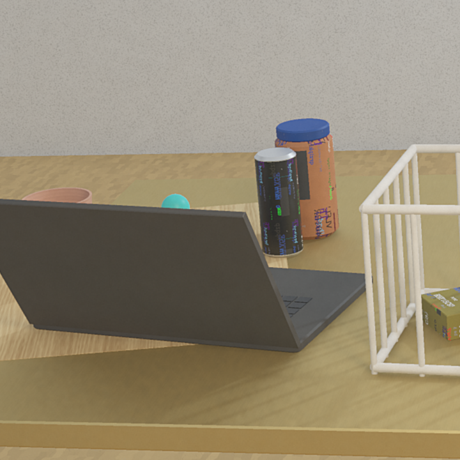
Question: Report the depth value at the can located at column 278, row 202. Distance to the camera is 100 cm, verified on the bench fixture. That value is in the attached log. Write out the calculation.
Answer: Distance = 100.0 cm, as given
There's nothing to calculate: the depth is 100.0 cm.
